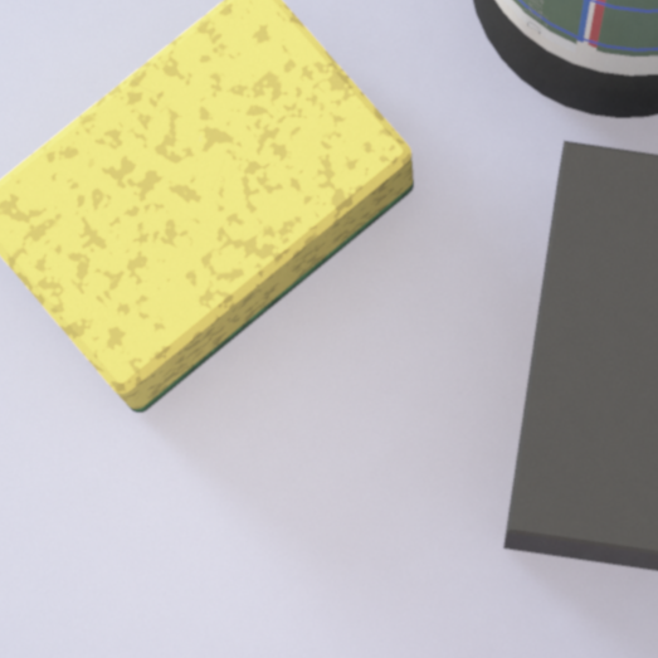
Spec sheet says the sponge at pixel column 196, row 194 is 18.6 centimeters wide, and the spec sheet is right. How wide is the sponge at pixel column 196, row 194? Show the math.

Actual size = 18.6 cm, as given
Answer: 18.6 cm
